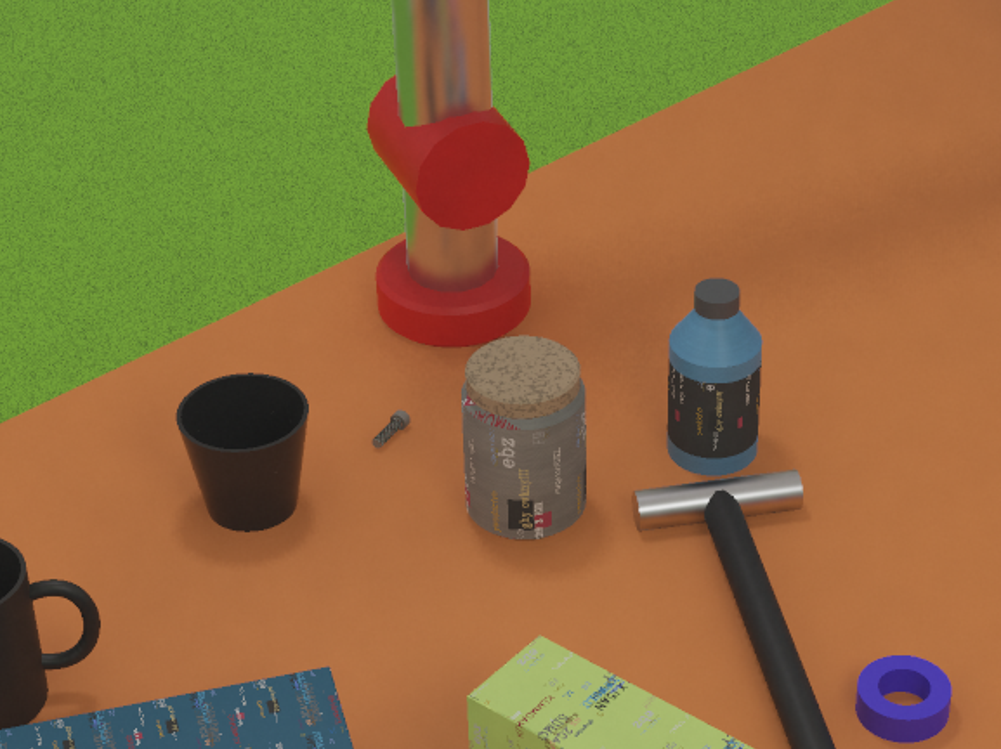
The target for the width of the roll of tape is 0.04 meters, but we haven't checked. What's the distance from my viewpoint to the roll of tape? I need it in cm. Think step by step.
Real size ≈ 5.5 cm
Endpoints: (858, 695), (949, 703)
Apparent size = √((949 - 858)² + (703 - 695)²) = 91 px
Focal length ≈ 2560 px
Distance = focal length · real size / apparent size = 2560 · 5.5 / 91 = 154.7 cm
